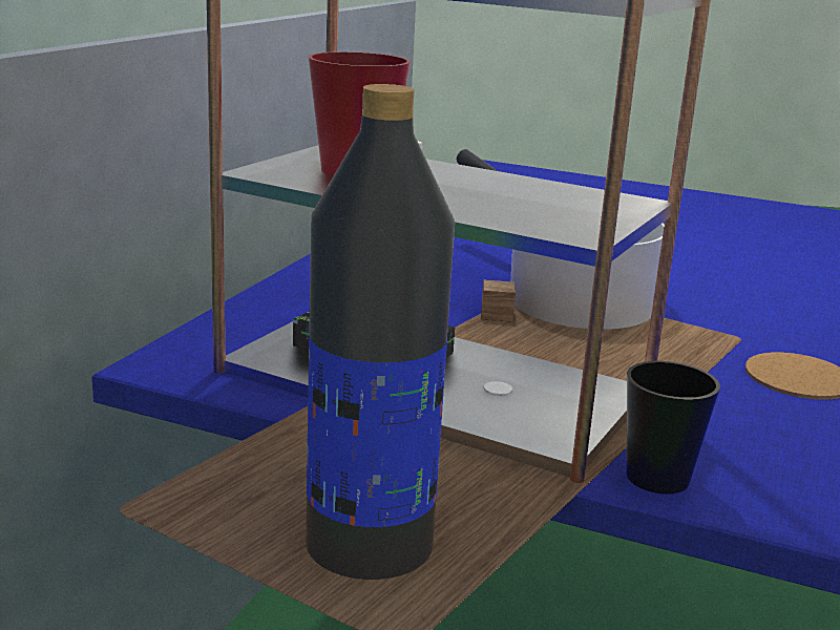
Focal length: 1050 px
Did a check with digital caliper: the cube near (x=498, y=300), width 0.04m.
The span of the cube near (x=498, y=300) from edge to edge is 0.04m.
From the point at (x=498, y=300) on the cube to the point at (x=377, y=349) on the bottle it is 0.606m.
